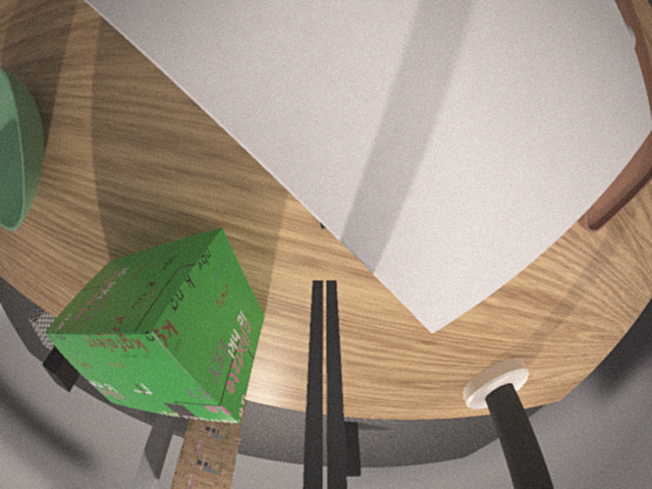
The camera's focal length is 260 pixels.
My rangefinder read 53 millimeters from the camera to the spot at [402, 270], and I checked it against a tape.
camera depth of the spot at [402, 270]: 53 millimeters
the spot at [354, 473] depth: 1229 millimeters
